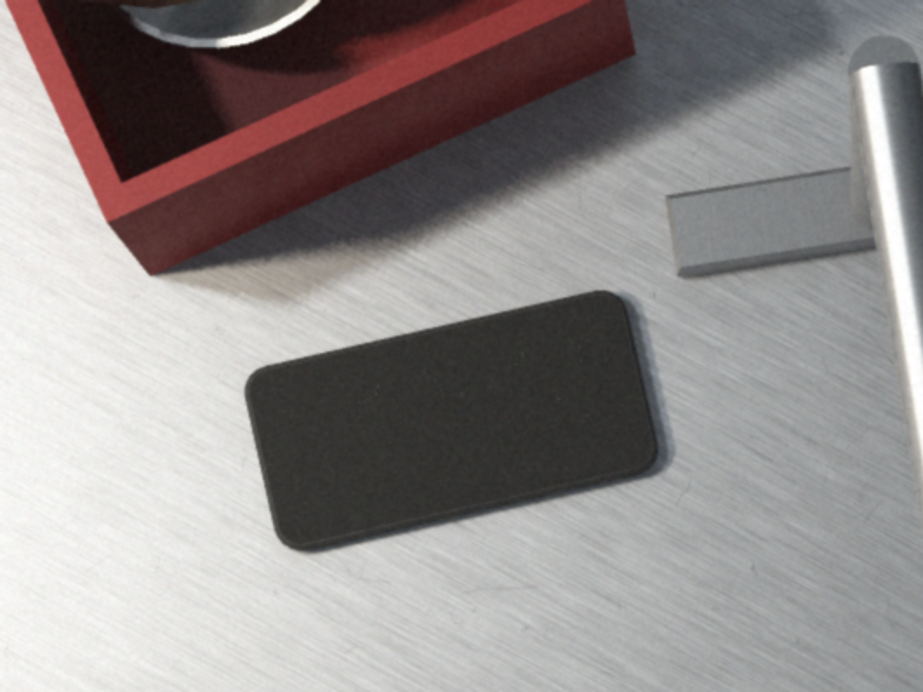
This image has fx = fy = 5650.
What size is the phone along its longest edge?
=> About 0.15 meters
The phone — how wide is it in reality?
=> About 0.07 meters
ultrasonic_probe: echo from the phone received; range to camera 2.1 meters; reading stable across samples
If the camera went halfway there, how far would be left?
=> 1.05 meters
